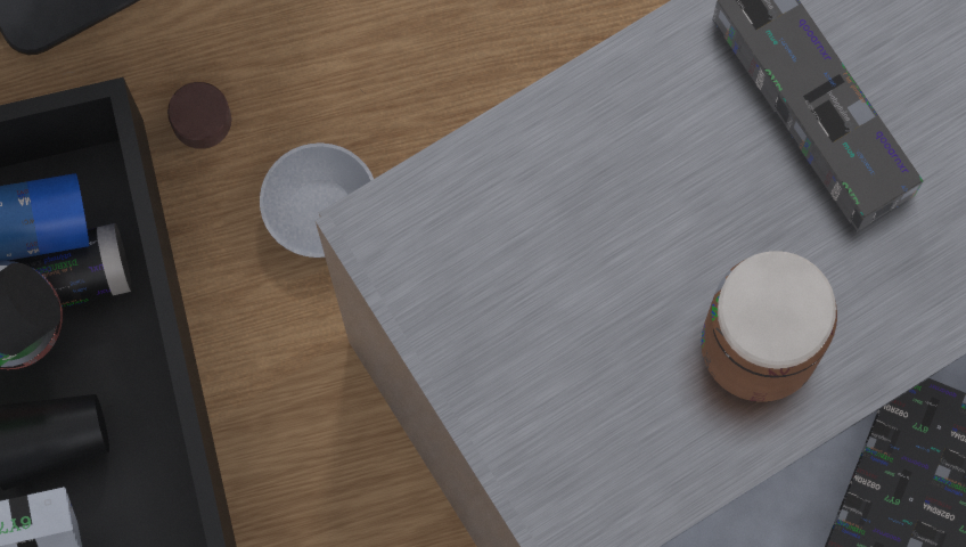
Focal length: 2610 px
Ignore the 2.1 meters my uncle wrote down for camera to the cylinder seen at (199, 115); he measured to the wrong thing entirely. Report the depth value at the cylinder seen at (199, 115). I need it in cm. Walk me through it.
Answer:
Physical span ≈ 5.0 cm
Edges: (172, 127), (227, 103)
Apparent span = √((227 - 172)² + (127 - 103)²) = 60 px
Distance from the camera = focal length × physical span / apparent span = 2610 × 5.0 / 60 = 217.5 cm
